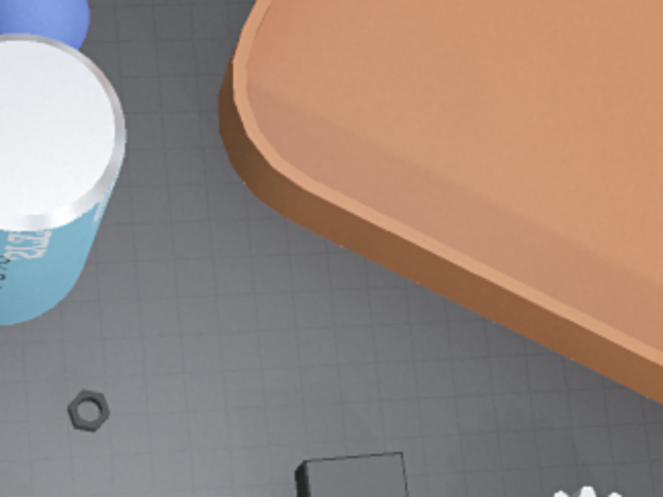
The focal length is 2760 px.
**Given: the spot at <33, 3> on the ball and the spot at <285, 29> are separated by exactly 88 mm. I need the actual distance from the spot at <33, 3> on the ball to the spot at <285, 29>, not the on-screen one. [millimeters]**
88 mm

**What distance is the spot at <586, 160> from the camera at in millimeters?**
878 mm

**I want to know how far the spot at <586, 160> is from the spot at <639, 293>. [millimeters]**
46 mm

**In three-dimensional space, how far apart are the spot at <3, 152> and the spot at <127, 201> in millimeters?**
116 mm

